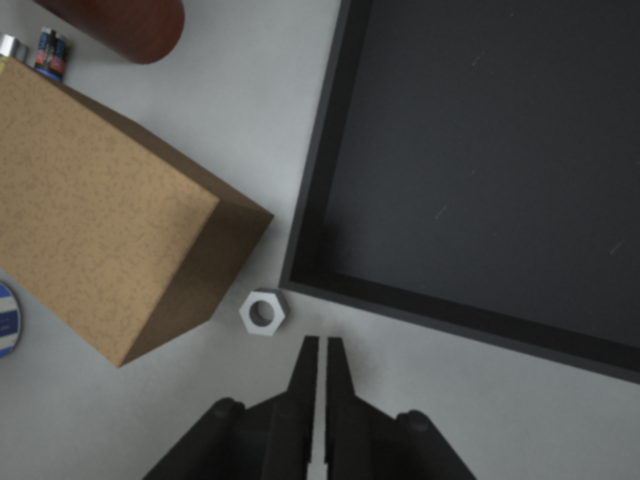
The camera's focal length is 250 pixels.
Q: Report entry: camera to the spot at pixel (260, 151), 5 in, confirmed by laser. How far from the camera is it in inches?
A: 5
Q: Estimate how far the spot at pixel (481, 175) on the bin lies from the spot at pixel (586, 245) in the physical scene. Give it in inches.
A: 2
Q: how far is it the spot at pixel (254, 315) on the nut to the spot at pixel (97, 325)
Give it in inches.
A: 2
